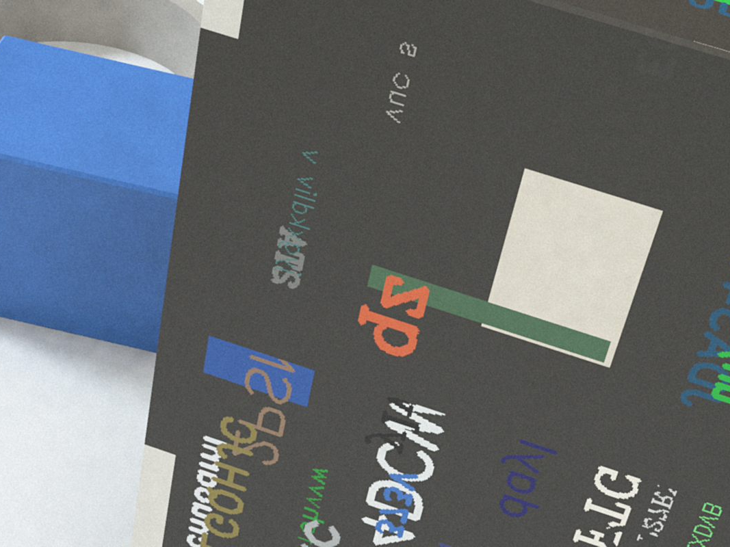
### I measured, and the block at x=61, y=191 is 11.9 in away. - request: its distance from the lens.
11.9 in

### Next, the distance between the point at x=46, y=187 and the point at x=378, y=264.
4.6 in

